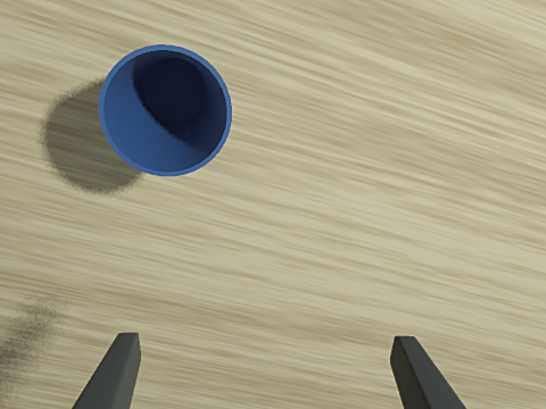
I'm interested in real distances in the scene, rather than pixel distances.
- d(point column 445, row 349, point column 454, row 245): 11.8 centimeters
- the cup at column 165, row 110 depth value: 37.2 centimeters
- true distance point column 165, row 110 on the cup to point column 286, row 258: 16.9 centimeters
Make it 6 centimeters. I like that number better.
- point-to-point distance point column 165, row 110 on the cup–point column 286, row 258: 16.9 centimeters
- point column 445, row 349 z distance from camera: 50.4 centimeters
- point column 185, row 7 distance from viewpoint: 35.1 centimeters
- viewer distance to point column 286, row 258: 43.9 centimeters
